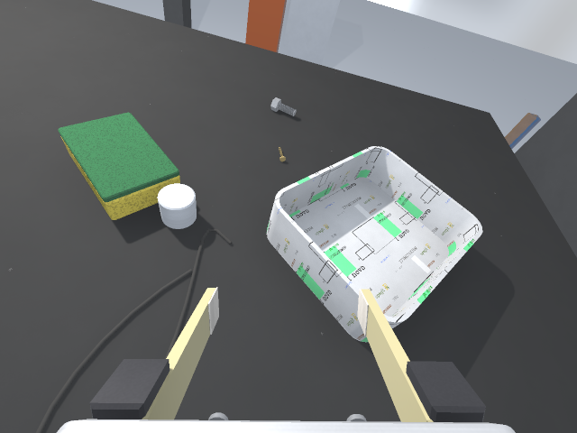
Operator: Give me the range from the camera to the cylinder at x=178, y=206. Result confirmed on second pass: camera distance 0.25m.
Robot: 0.25m
